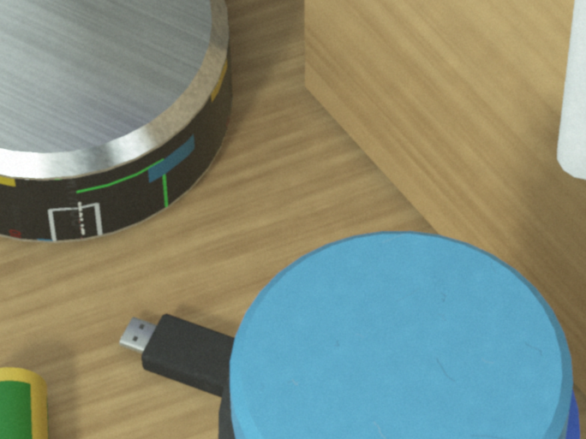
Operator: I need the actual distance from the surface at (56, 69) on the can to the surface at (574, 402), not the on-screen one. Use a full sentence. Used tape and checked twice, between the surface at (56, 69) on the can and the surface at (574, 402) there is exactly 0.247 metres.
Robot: Between the surface at (56, 69) on the can and the surface at (574, 402), the distance is 0.247 metres.
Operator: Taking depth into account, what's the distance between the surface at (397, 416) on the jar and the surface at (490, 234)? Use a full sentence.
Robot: The direct distance between the surface at (397, 416) on the jar and the surface at (490, 234) works out to 0.208 metres.
